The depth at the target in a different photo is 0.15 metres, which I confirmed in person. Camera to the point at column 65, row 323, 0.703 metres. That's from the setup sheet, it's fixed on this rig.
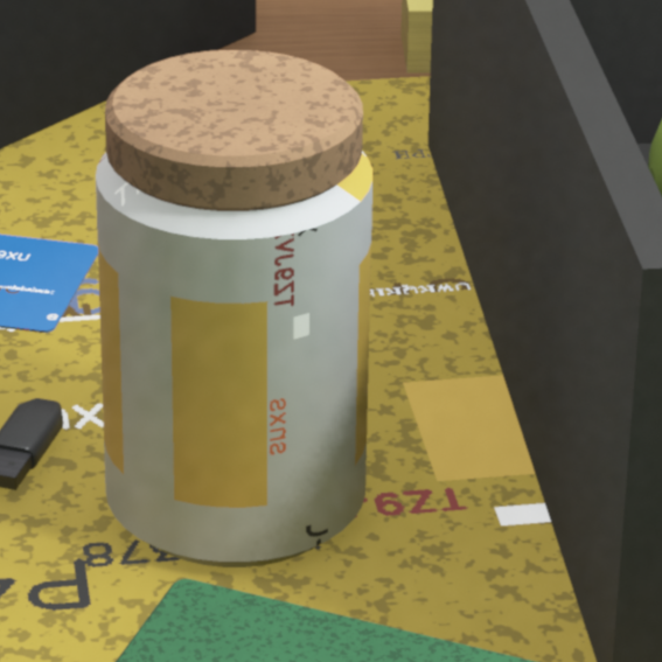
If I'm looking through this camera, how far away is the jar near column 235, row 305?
~0.575 metres

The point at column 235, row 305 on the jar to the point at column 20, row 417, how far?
~0.098 metres

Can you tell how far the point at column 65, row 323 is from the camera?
0.703 metres

